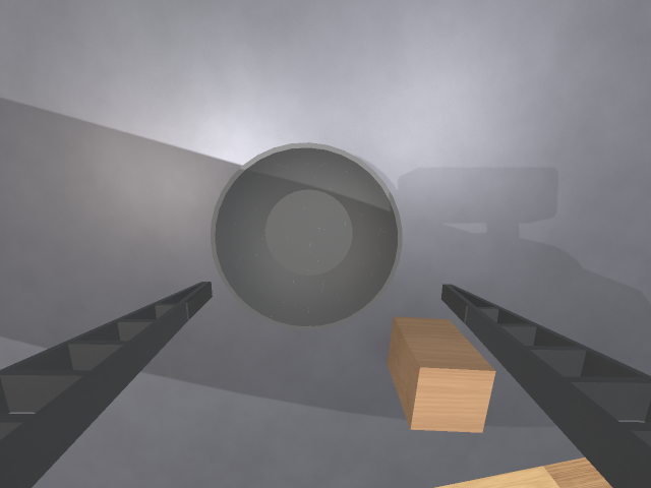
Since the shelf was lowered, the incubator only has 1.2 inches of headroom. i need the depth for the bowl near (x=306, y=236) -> The camera is 8.8 inches from the bowl near (x=306, y=236).
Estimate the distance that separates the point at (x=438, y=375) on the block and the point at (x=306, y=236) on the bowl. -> Roughly 5.1 inches.
